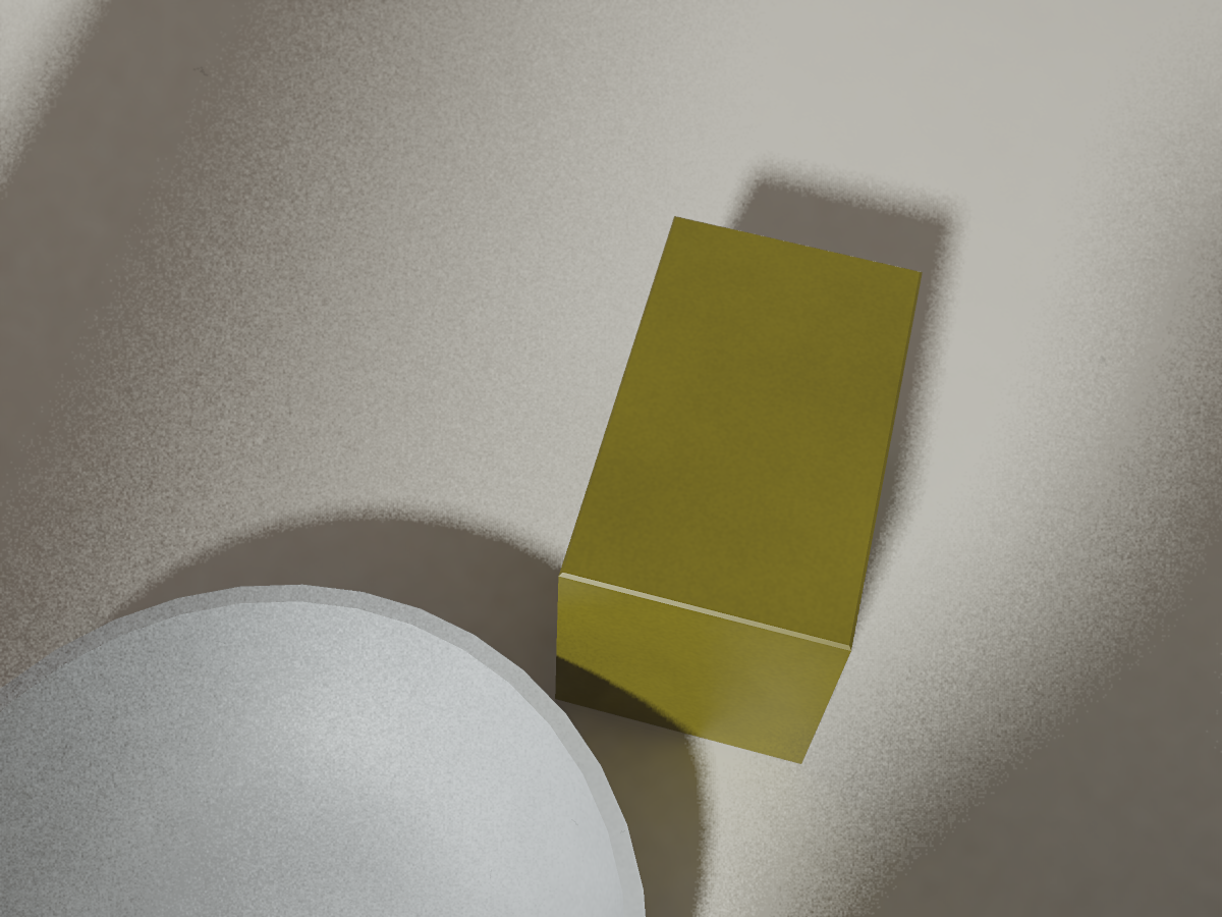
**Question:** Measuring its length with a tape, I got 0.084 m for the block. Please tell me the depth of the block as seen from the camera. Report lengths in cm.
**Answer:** 21.3

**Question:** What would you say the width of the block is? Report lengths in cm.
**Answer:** 4.3

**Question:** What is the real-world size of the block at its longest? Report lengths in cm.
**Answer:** 8.4

